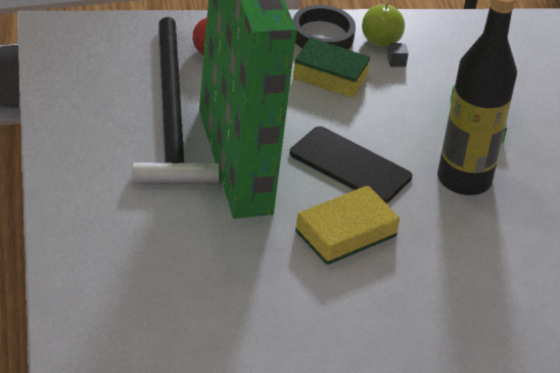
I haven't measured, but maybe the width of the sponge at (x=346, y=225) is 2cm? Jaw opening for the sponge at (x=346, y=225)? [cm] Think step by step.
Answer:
Depth ≈ 207.0 cm
Endpoints: (336, 197), (358, 252)
Apparent span = √((358 - 336)² + (252 - 197)²) = 59 px
Focal length ≈ 1630 px
Real span = depth · apparent span / focal length = 207.0 · 59 / 1630 = 7.5 cm
